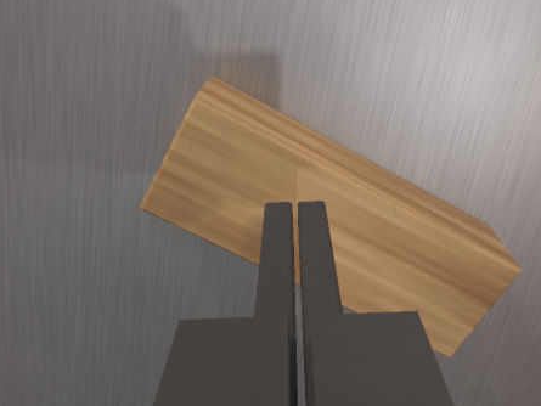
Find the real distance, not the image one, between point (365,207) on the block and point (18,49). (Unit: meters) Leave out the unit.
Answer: 0.127
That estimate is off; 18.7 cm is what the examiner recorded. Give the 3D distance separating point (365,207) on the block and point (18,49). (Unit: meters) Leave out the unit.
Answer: 0.187
